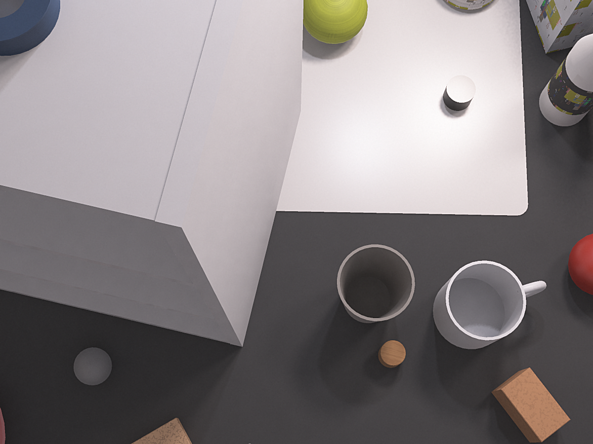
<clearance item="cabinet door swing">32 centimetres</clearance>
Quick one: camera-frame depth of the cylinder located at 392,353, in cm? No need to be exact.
105
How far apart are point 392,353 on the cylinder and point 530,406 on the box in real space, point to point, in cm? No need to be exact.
16
